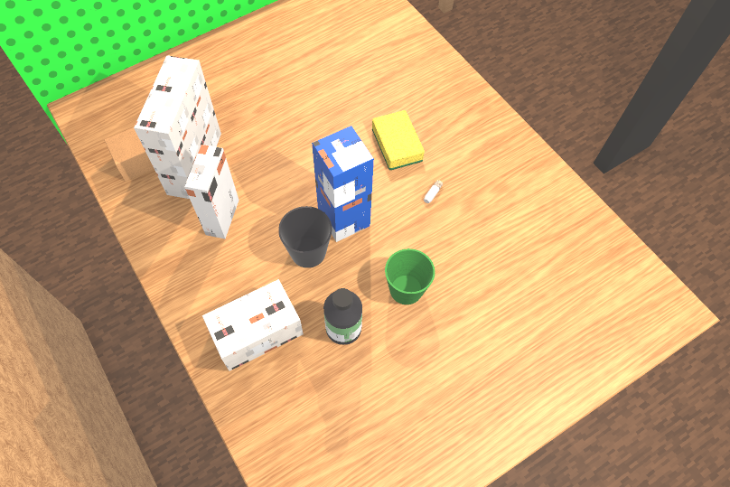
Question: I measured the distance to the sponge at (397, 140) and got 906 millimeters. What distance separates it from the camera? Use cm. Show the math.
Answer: Depth ≈ 90.6 cm (given)
There's nothing to calculate: the depth is 90.6 cm.
